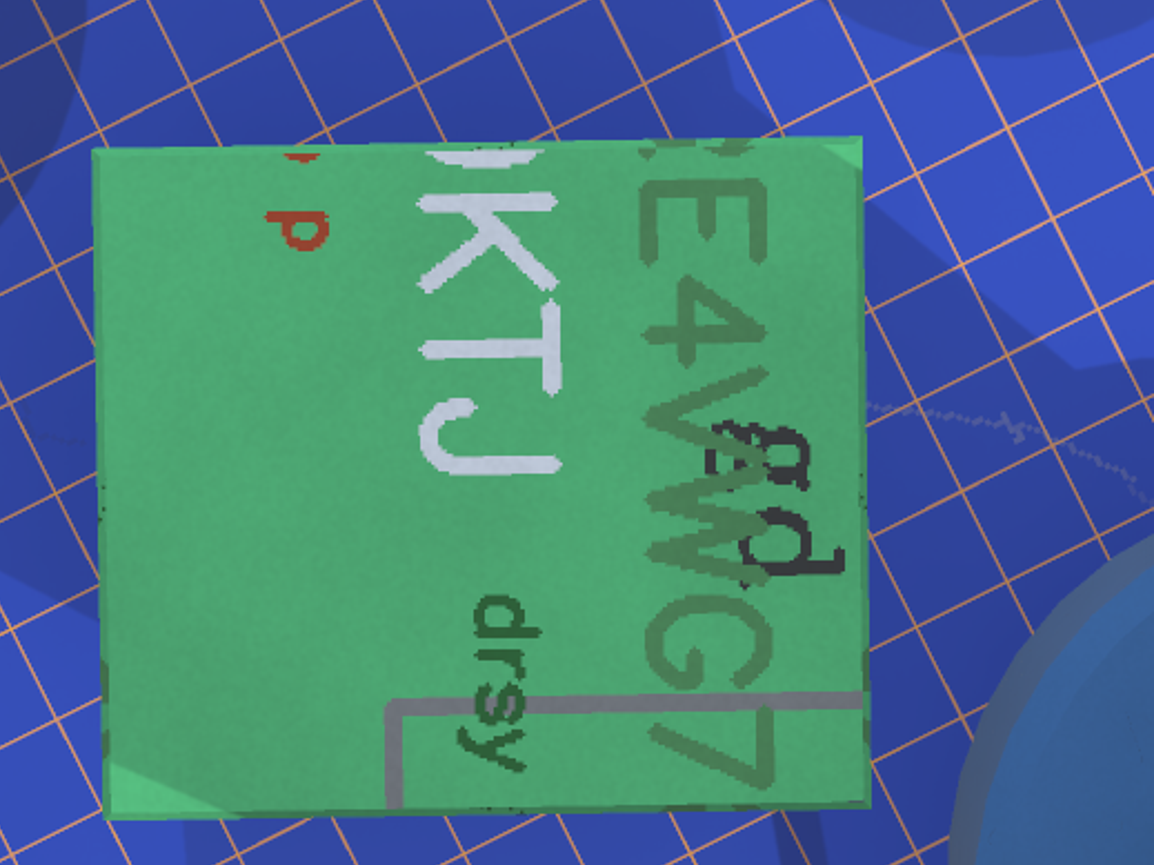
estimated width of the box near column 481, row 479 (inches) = 2.8
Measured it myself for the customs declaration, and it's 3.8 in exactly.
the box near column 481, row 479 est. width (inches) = 3.8
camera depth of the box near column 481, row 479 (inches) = 24.6
